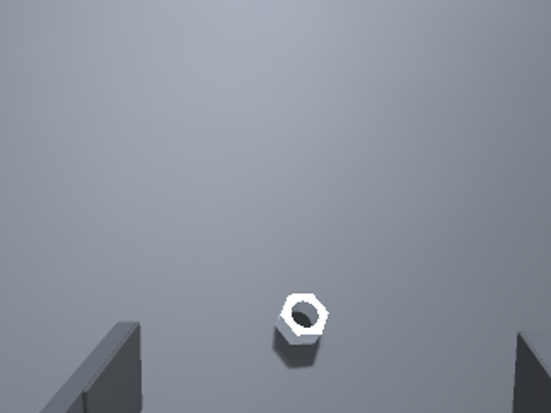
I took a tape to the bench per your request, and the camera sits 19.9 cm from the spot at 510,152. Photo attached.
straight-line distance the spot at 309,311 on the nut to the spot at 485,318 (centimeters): 4.7
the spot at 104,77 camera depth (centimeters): 17.1
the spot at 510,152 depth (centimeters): 19.9
